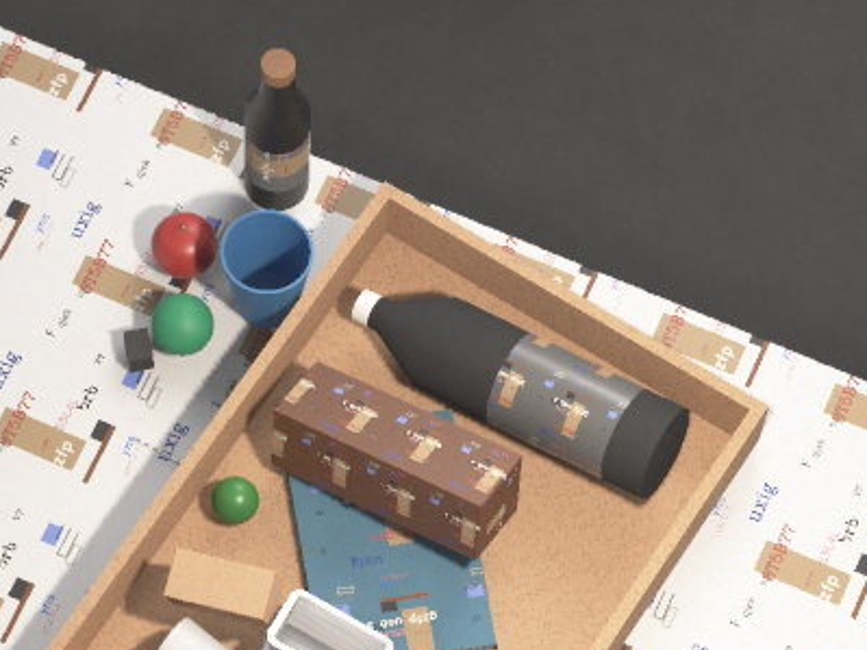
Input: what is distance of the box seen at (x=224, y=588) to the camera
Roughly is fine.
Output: 3.7 metres
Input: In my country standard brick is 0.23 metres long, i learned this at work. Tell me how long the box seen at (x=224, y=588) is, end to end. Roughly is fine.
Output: 0.1 metres
